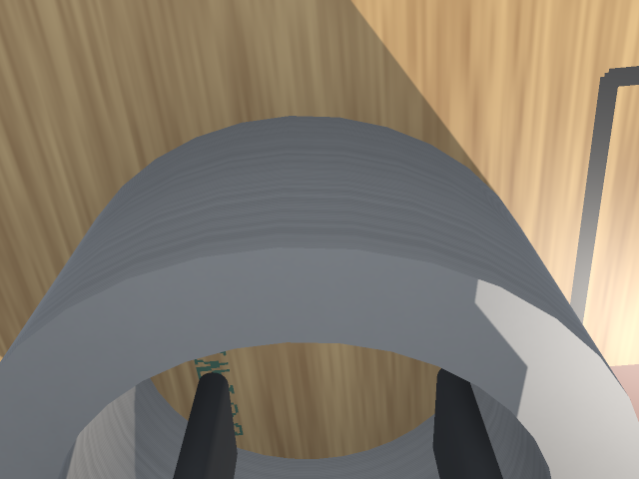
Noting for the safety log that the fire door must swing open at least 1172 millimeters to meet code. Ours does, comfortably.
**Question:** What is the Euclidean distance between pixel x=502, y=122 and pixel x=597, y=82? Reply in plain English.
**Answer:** A string stretched from pixel x=502, y=122 to pixel x=597, y=82 would measure 18 millimeters.

